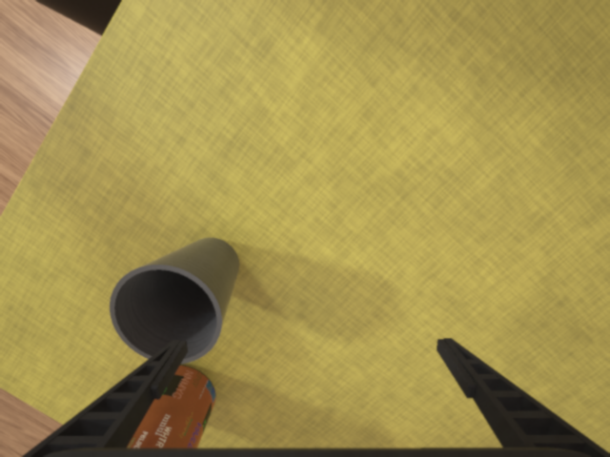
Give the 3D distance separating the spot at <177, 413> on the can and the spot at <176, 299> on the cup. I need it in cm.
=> 9.3 cm.
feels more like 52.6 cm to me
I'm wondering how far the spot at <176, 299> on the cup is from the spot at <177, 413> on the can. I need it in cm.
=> 9.3 cm.
